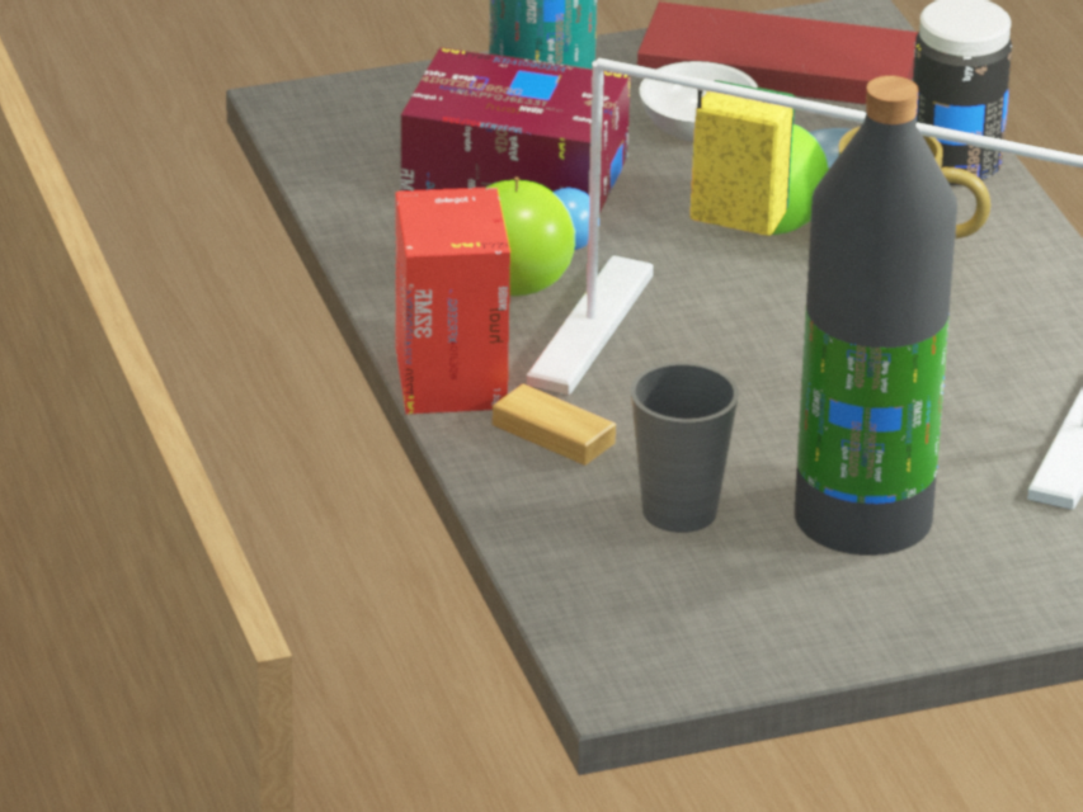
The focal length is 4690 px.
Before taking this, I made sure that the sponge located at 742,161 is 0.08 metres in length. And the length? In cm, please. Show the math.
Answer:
Real size = 8.0 cm (from the question)
No estimate is needed, so the answer is 8.0 cm.
